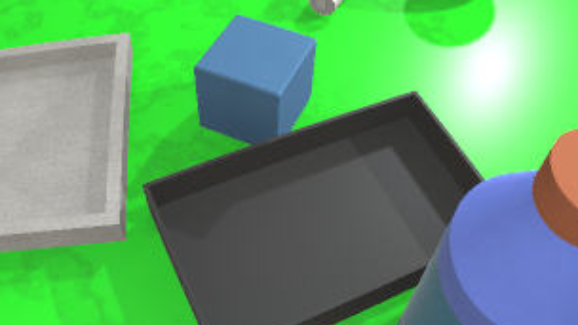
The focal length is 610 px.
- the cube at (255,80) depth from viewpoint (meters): 0.281
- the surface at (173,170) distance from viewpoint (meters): 0.304
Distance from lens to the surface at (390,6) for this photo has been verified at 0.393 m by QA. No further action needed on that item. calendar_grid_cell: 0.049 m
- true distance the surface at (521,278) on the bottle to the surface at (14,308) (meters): 0.219
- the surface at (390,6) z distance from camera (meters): 0.393
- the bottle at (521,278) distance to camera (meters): 0.154
